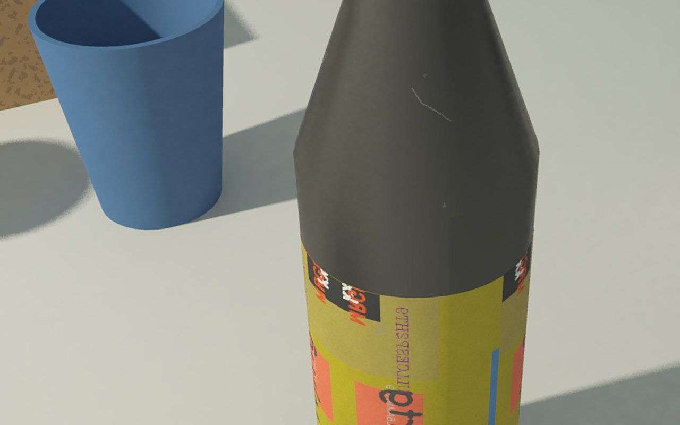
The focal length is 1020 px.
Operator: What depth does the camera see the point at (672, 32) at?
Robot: 0.592 metres
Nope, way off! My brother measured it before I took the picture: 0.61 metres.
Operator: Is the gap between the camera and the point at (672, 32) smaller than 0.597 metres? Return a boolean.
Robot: false
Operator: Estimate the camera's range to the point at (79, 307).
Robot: 0.433 metres
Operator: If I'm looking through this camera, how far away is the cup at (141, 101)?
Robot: 0.425 metres
